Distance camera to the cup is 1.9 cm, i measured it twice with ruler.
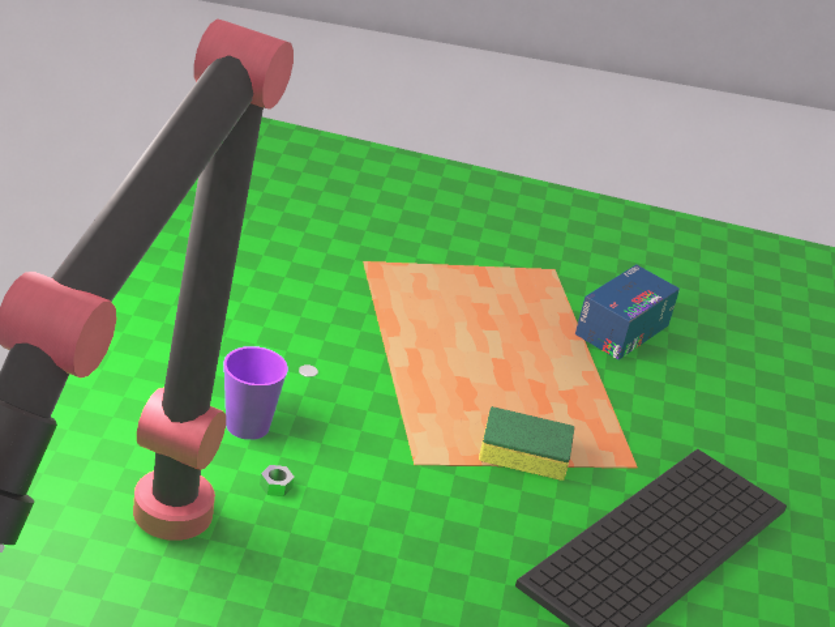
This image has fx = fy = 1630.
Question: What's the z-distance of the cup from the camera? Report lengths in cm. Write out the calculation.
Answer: 1.9 cm can't be right, so I'll go by the picture.
Real span ≈ 10.5 cm
Opposite edges: (255, 346), (255, 438)
Span in the image = 438 − 346 = 92 px
Depth = focal length × real span / span in the image = 1630 × 10.5 / 92 = 186.0 cm
